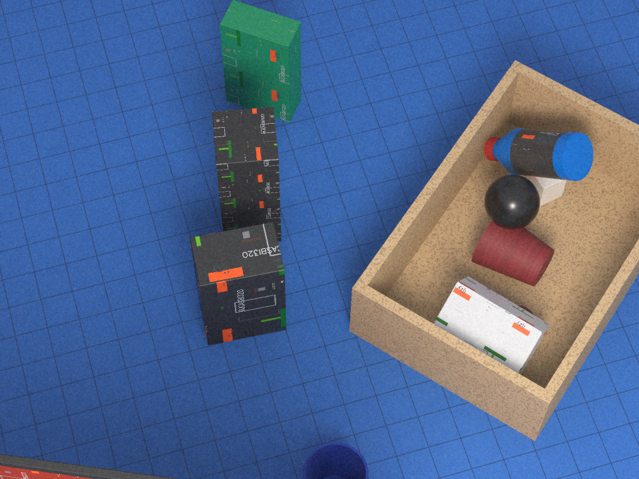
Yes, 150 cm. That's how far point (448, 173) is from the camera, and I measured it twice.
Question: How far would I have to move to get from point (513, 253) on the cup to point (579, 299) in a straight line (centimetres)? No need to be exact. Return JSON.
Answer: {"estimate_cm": 9}

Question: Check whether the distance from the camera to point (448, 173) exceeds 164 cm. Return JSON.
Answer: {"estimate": false}

